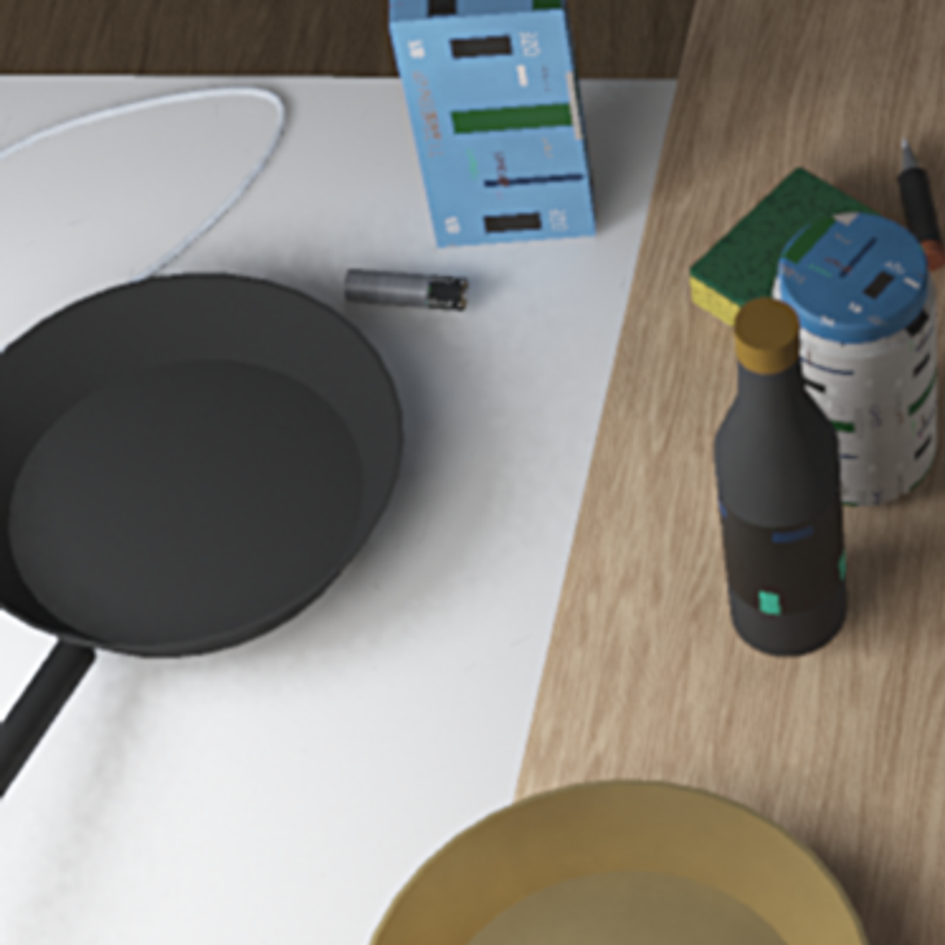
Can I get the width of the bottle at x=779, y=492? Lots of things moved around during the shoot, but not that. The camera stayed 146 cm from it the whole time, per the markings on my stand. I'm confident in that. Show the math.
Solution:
Depth: about 146.0 cm (from the question)
Opposite edges: (716, 480), (840, 474)
Size in the image = sqrt((840 - 716)^2 + (480 - 474)^2) = 124 px
Focal length: about 3110 px
True size = depth * size in the image / focal length = 146.0 * 124 / 3110 = 5.8 cm
